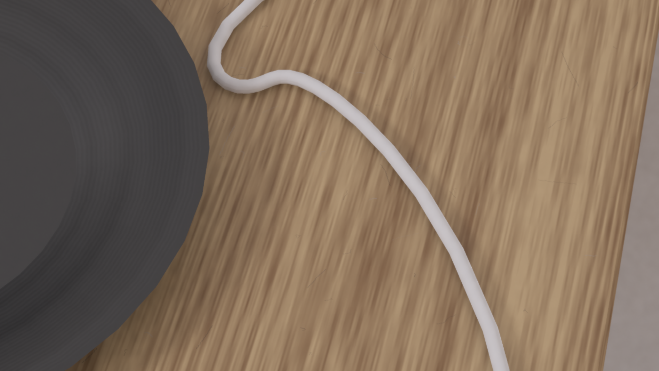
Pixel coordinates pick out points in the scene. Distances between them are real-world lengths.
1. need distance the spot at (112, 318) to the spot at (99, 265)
3 centimeters
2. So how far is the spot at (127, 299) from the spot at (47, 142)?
9.4 centimeters
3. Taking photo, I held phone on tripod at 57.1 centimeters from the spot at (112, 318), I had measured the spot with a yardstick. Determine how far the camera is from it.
57.1 centimeters
